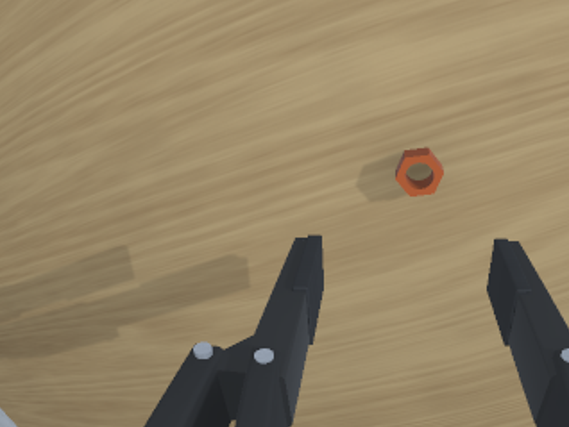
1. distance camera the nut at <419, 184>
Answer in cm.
20.4 centimeters
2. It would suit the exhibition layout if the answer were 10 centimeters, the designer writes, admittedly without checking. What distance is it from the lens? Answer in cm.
20.4 centimeters
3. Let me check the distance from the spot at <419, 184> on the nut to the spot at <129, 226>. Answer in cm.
16.4 centimeters
